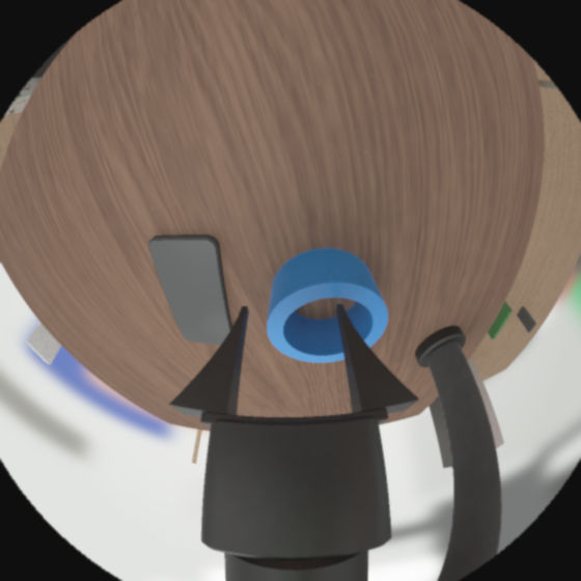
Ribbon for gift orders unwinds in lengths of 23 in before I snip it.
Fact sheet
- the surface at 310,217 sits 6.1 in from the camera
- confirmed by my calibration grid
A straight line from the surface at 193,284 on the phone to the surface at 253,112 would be 6.3 in long.
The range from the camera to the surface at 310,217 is 6.1 in.
